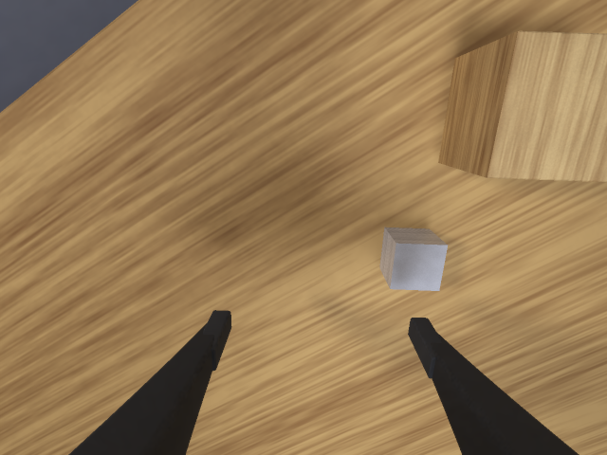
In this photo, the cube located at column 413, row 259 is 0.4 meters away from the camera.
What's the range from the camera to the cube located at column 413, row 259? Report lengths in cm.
40 centimeters
